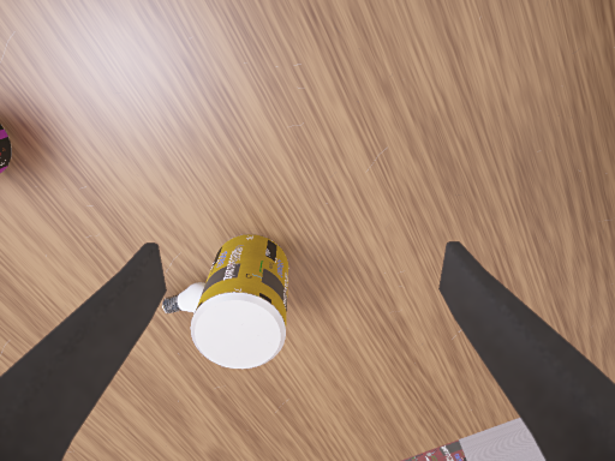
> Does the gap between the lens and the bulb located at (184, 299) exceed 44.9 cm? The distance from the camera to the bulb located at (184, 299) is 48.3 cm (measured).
yes
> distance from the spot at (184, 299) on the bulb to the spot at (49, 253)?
16.7 cm
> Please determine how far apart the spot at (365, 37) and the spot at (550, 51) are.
18.2 cm
